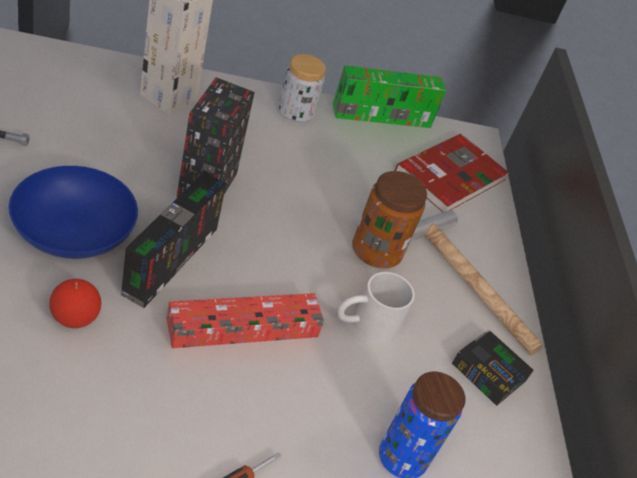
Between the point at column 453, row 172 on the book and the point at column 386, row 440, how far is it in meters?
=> ~0.584 m
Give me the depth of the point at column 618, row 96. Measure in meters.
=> ~3.679 m
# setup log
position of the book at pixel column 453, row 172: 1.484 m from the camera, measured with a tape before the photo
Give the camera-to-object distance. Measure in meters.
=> 1.484 m
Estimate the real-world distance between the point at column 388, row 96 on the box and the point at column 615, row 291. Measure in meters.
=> ~0.554 m
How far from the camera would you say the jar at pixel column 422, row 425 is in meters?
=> ~0.977 m
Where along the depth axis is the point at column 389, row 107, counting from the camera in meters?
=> ~1.537 m
